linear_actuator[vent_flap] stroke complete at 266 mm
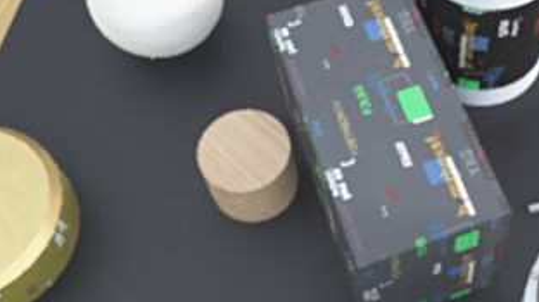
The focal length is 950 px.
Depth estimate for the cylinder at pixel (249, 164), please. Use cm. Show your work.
Physical size ≈ 4.0 cm
Edges: (207, 184), (291, 146)
Size in pixels = √((291 − 207)² + (184 − 146)²) = 92 px
Distance from the camera = focal length × physical size / size in pixels = 950 × 4.0 / 92 = 41.3 cm
